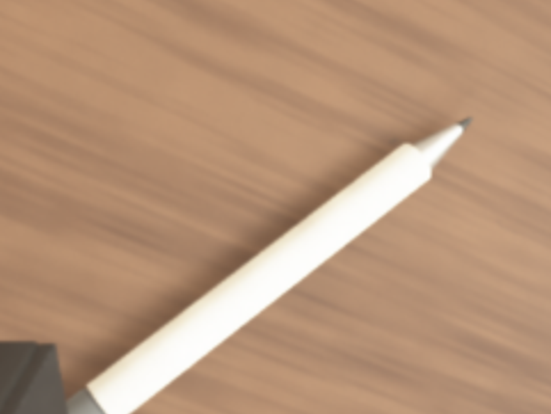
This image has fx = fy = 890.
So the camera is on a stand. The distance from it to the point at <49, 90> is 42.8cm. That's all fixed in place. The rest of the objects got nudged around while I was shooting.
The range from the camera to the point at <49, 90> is 42.8cm.
